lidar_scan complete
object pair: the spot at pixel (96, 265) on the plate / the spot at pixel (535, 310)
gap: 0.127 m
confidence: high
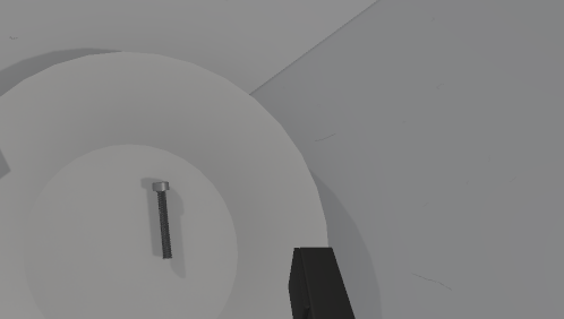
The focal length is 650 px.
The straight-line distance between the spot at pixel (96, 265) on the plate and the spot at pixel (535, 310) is 0.127 m.
